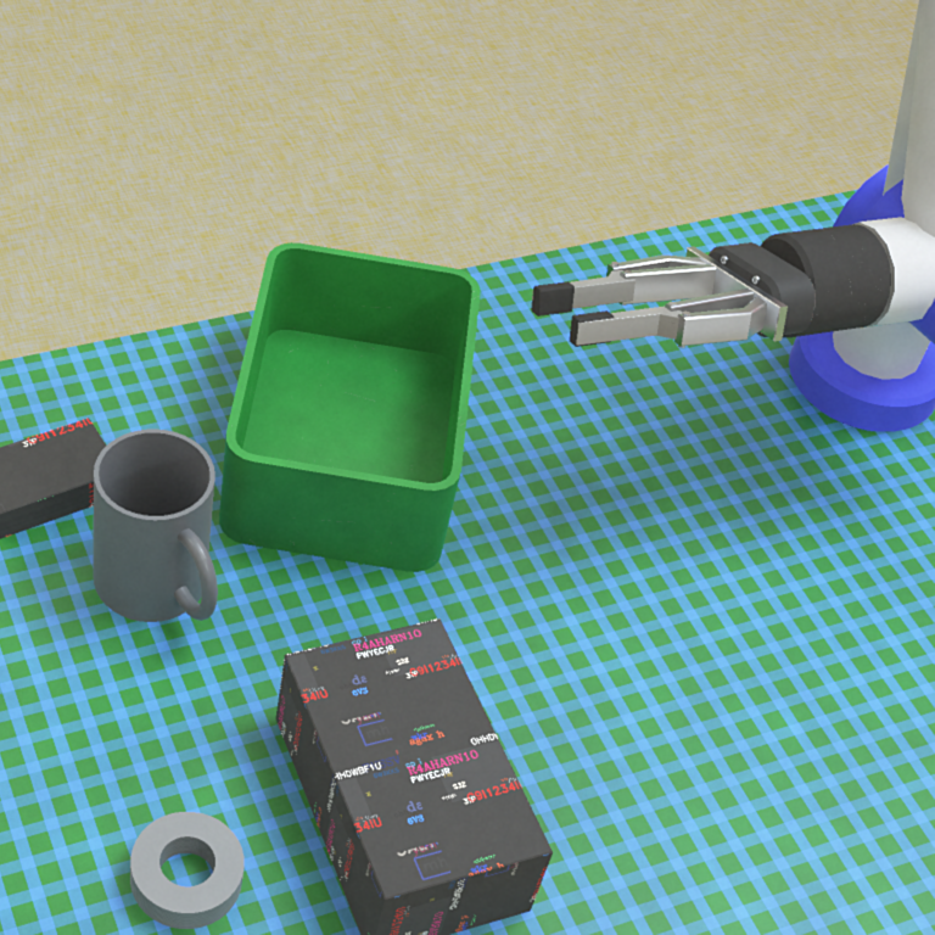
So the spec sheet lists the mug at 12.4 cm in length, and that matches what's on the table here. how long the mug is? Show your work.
True span ≈ 12.4 cm (from the question)
So the length is 12.4 cm.
